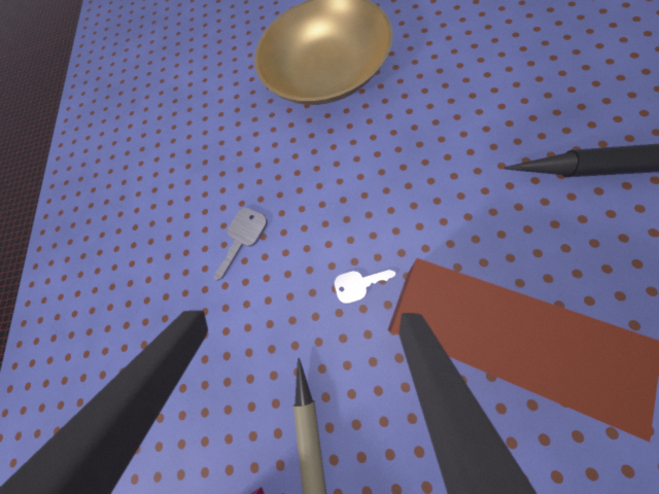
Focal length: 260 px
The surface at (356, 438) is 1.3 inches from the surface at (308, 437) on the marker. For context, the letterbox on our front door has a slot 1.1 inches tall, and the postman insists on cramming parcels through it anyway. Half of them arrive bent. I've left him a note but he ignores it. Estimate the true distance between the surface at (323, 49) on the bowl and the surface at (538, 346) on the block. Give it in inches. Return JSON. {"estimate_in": 12.3}
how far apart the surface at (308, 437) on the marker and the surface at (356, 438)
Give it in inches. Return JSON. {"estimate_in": 1.3}
